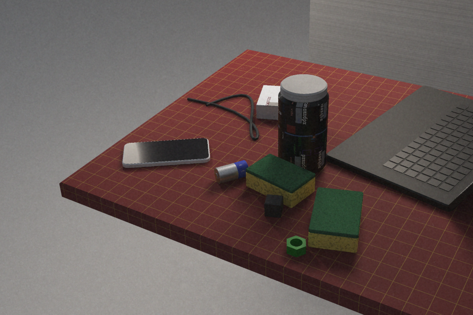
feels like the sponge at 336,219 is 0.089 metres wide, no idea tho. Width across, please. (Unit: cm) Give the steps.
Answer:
Depth ~ 91.3 cm
Edges: (311, 217), (360, 222)
Size in pixels = sqrt((360 - 311)**2 + (222 - 217)**2) = 49 px
Focal length ~ 670 px
Real size = depth * size in pixels / focal length = 91.3 * 49 / 670 = 6.7 cm
